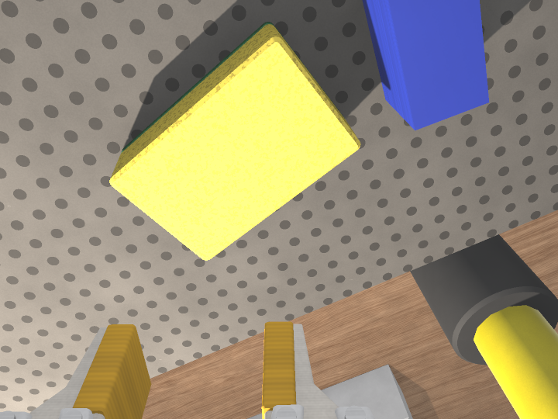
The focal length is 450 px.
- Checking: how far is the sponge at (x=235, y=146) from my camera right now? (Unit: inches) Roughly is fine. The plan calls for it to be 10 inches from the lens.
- The depth of the sponge at (x=235, y=146) is 9 inches.
